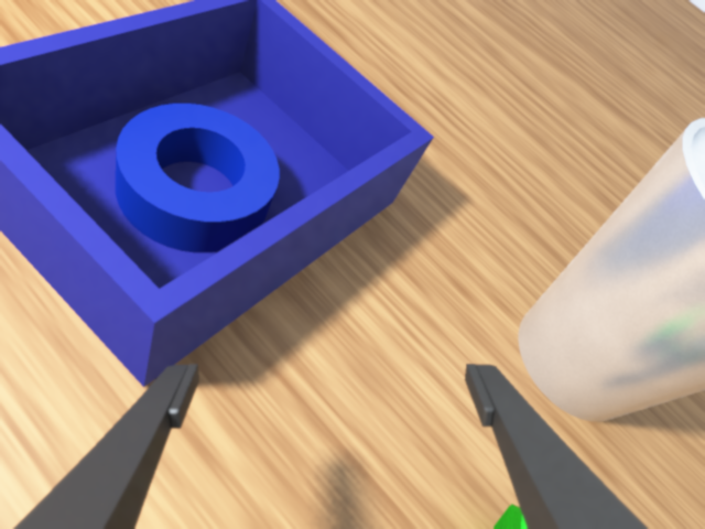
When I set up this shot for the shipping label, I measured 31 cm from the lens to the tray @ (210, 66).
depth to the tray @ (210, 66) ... 31 cm
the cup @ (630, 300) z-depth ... 22 cm
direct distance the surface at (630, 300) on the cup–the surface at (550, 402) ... 8 cm
